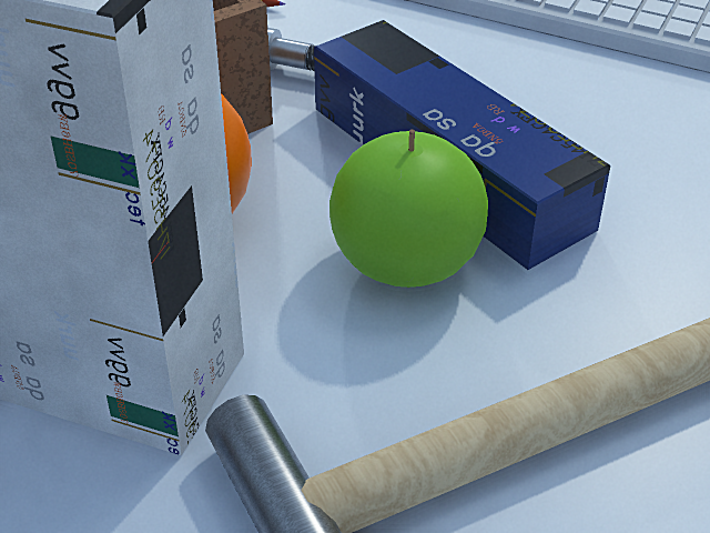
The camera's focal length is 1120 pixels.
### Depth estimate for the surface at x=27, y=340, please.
442 mm

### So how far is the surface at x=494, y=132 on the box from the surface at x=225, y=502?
230 mm

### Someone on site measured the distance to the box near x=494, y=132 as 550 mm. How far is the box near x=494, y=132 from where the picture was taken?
550 mm

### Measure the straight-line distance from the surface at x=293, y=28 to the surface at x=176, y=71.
352 mm

